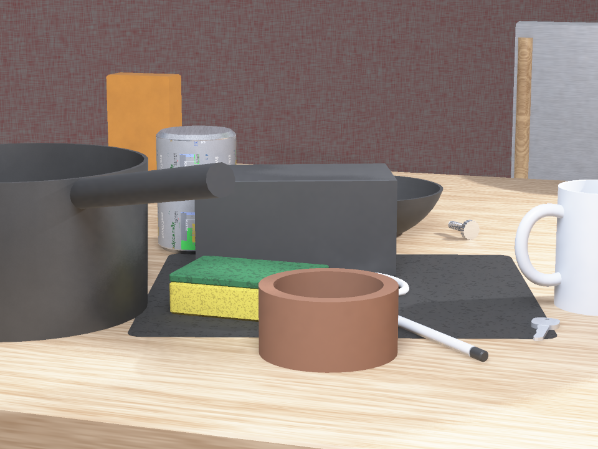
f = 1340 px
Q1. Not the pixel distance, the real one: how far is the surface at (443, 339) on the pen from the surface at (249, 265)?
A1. Roughly 184mm in a straight line.

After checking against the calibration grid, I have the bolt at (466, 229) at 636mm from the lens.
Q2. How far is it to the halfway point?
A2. That comes to 318mm.

